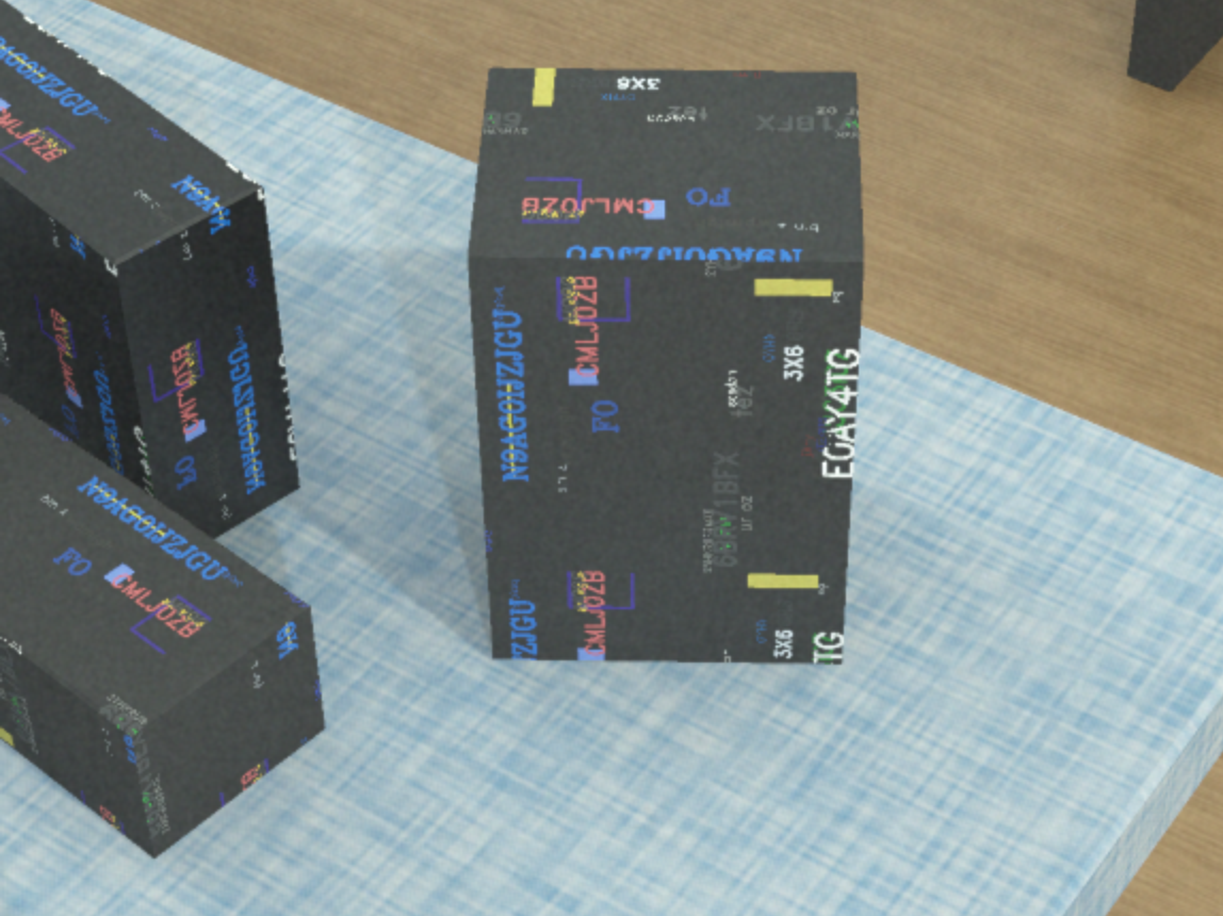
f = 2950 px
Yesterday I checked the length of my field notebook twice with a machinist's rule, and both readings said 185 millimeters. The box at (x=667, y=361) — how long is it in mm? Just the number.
126
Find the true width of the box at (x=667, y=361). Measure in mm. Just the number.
75
